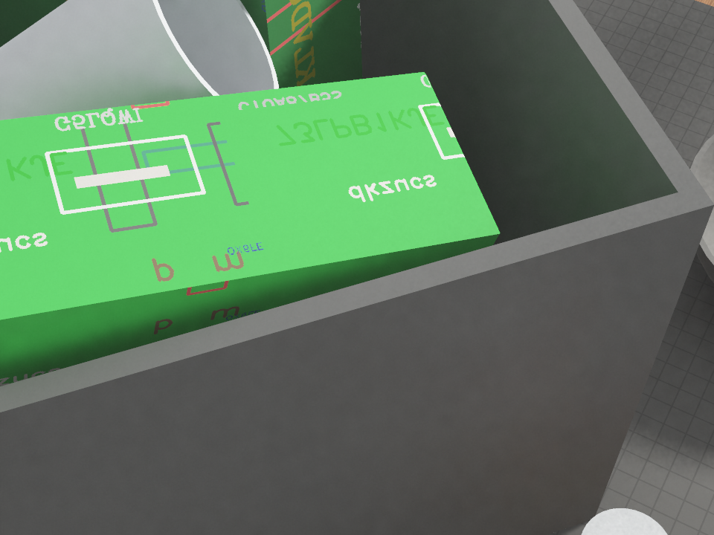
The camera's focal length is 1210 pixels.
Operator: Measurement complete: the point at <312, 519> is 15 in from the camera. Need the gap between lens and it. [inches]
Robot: 15 in.
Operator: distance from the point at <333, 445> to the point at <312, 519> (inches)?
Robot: 2 in.
